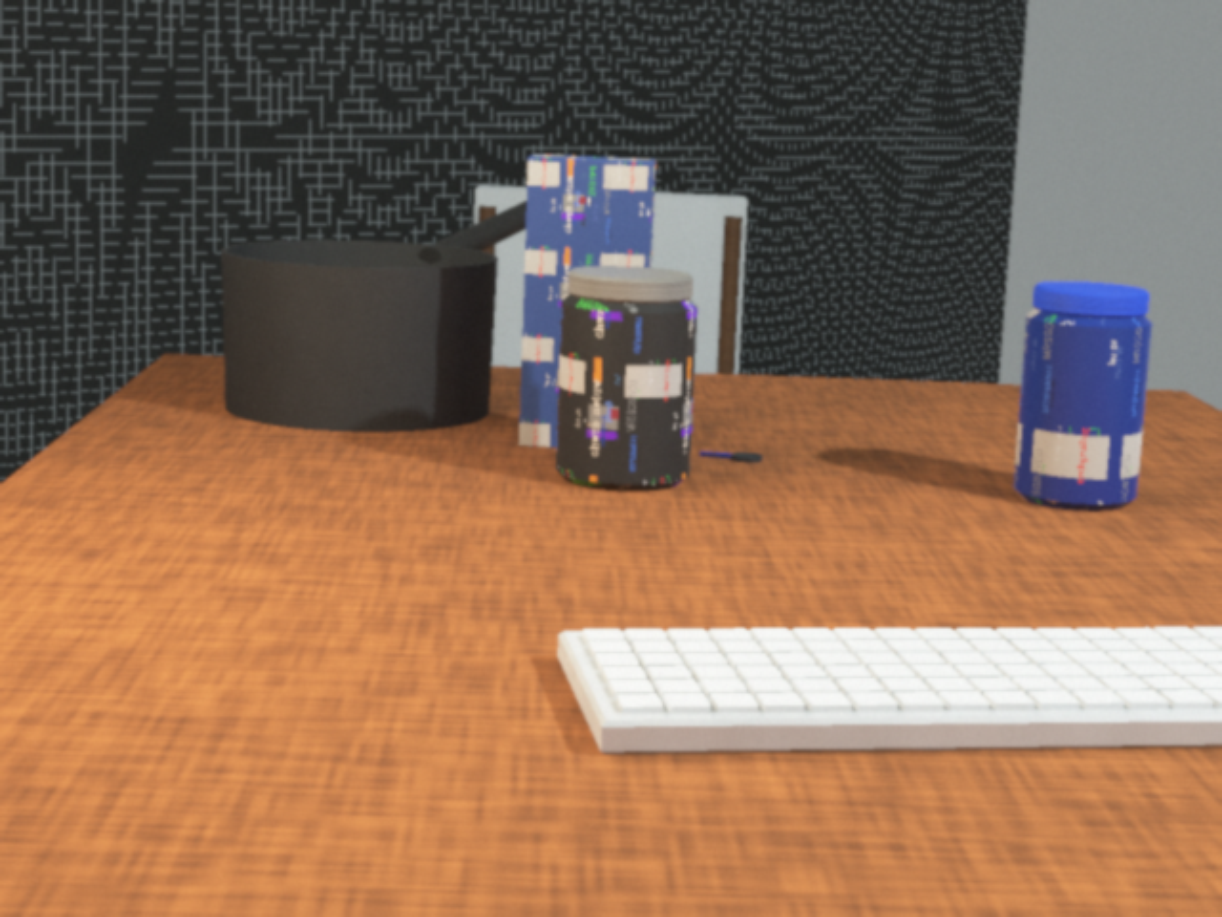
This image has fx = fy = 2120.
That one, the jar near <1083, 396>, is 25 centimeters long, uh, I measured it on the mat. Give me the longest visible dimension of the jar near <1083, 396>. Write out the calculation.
Actual size = 25.0 cm, as given
No estimate is needed, so the answer is 25.0 cm.
